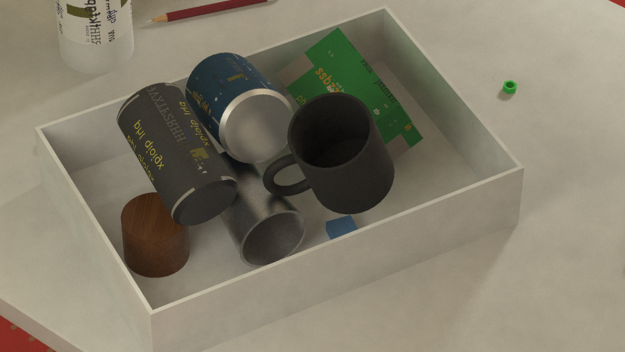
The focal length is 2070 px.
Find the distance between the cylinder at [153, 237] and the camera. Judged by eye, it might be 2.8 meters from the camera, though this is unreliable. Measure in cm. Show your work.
Real span ≈ 6.0 cm
Edge pixels: (122, 237), (188, 232)
Span in the image = √((188 − 122)² + (237 − 232)²) = 66 px
Depth = focal length × real span ÷ span in the image = 2070 × 6.0 ÷ 66 = 188.2 cm
